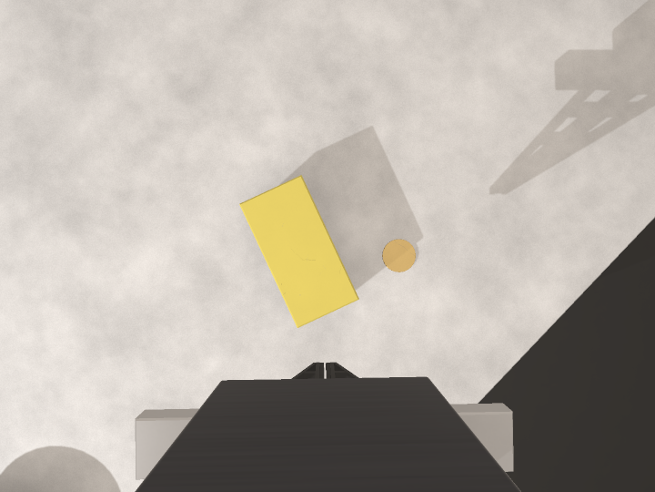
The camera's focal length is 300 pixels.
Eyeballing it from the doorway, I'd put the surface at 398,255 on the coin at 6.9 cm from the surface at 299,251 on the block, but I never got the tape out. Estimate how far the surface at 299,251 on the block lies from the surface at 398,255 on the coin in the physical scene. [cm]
Roughly 8.1 cm.
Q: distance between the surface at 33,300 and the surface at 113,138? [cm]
Roughly 14 cm.
